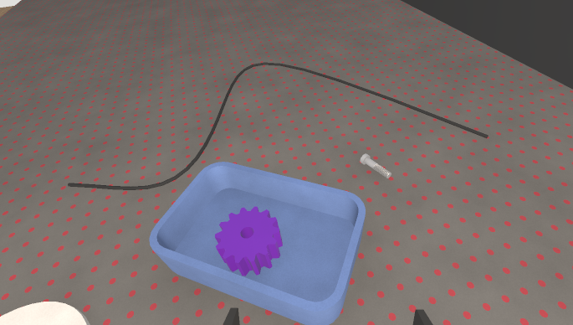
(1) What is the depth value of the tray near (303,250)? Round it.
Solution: roughly 19 cm
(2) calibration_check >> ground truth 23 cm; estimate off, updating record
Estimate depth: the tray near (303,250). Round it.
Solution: 23 cm
